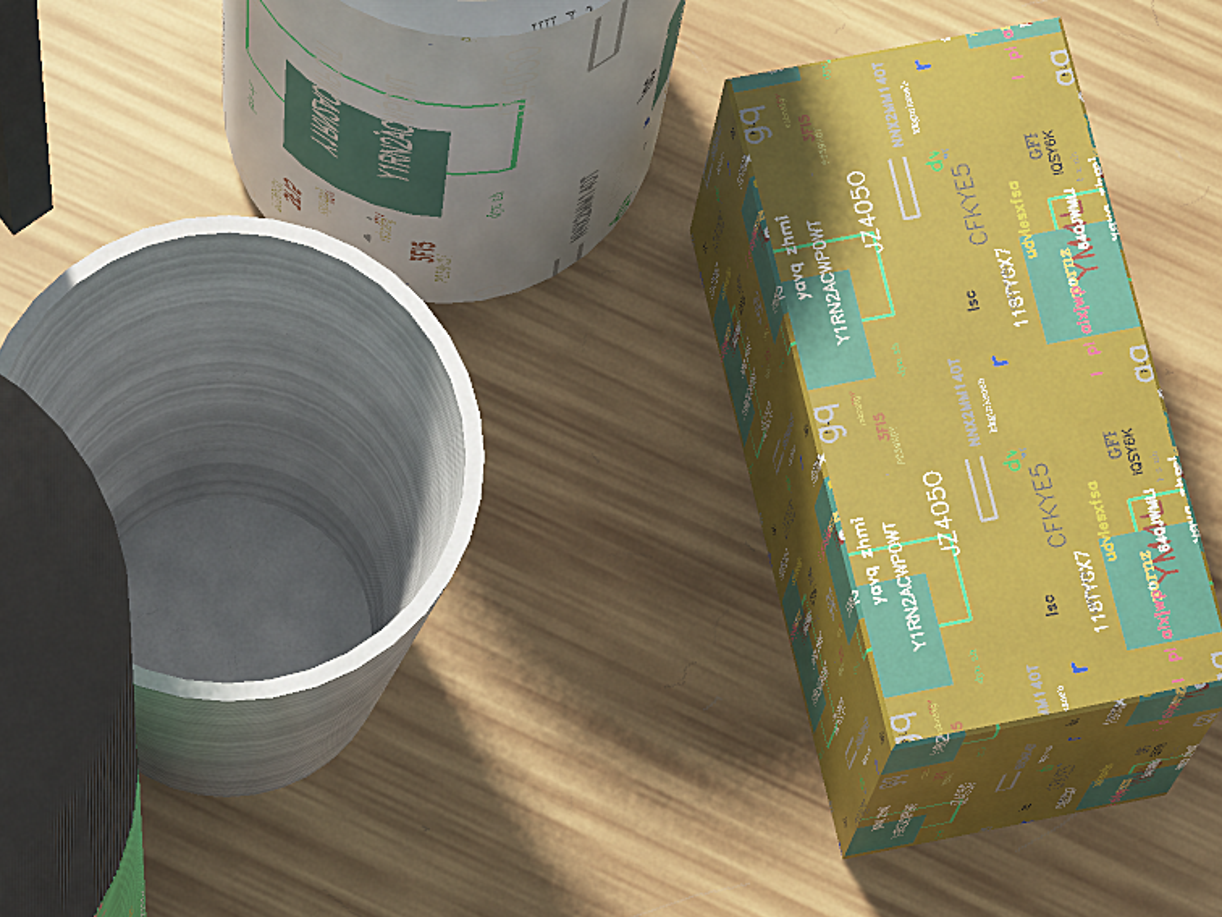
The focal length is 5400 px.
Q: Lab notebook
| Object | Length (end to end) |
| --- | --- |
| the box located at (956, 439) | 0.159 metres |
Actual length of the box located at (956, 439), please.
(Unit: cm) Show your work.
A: True size ≈ 15.9 cm (your figure)
No estimate is needed, so the answer is 15.9 cm.
